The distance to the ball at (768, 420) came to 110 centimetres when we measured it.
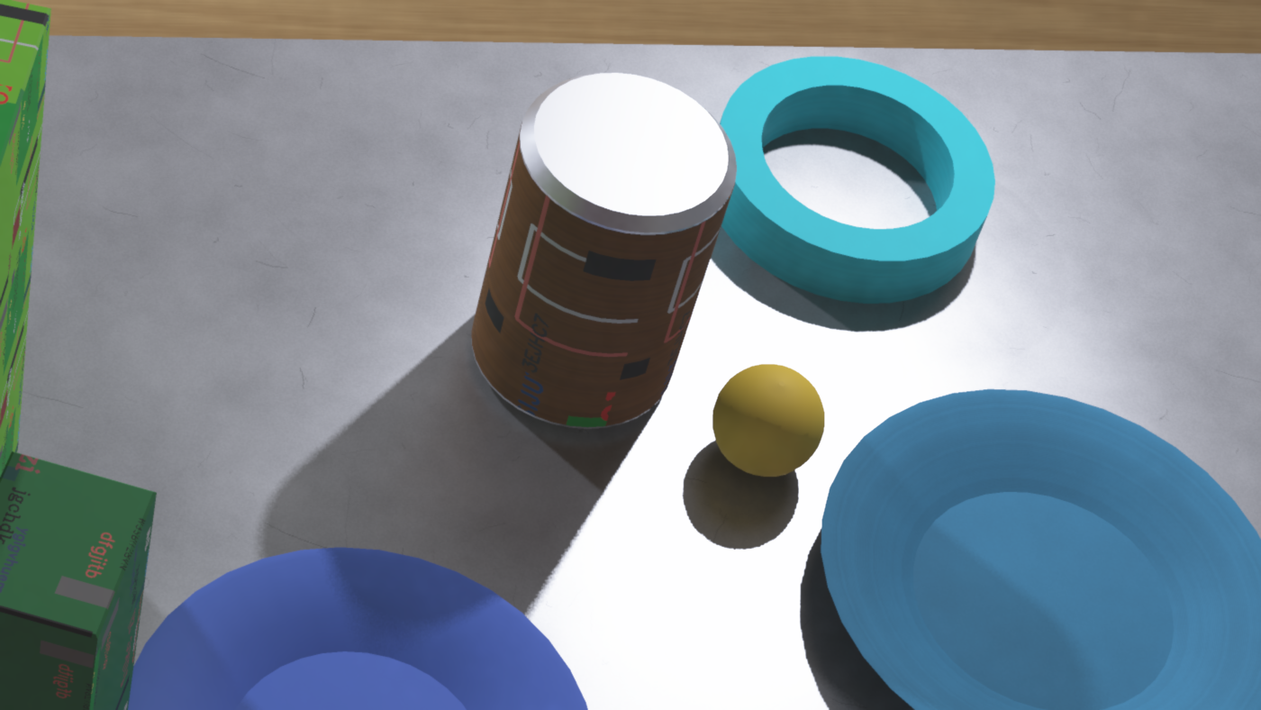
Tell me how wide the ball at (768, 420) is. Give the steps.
Distance from the camera ~ 110.0 cm, as given
Opposite edges: (712, 420), (824, 420)
Size in the image = 824 - 712 = 112 px
Focal length ~ 2990 px
True size = distance from the camera * size in the image / focal length = 110.0 * 112 / 2990 = 4.1 cm
